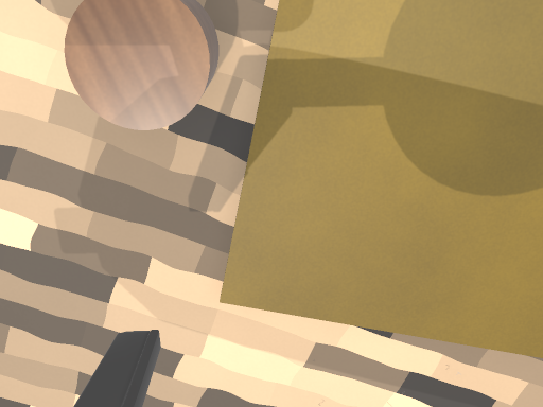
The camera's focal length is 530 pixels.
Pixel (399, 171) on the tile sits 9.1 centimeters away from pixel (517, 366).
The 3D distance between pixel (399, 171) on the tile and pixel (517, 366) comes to 9.1 centimeters.
